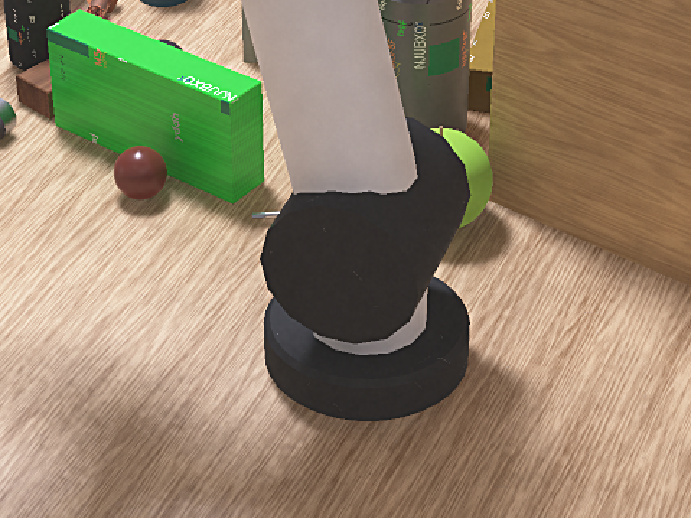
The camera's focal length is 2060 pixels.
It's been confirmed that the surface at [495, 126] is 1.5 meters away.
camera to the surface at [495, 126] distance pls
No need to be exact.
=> 1.5 meters
